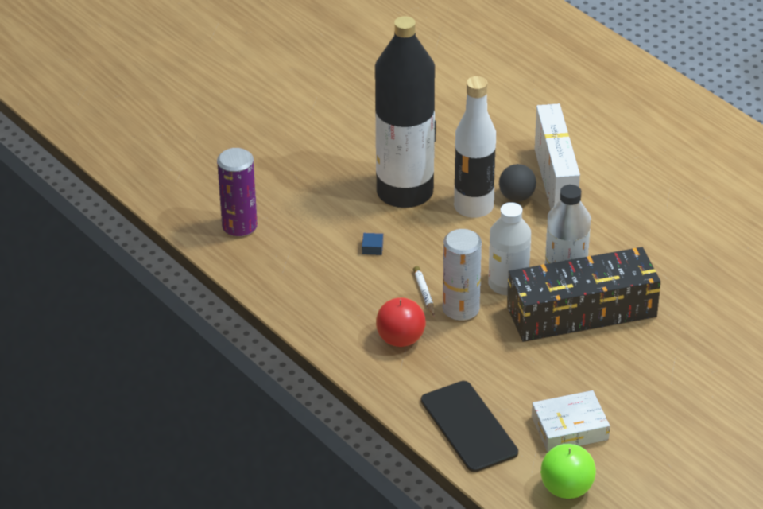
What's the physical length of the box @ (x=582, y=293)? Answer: 0.22 m
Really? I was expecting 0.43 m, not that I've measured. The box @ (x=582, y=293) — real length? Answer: 0.22 m
